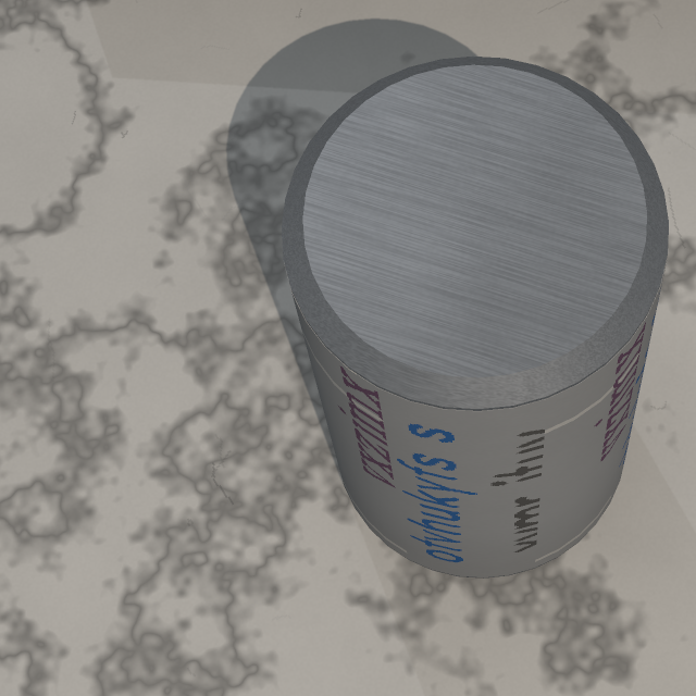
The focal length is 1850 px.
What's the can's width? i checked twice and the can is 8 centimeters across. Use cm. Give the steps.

True size = 8.0 cm (from the question)
There's nothing to calculate: the width is 8.0 cm.
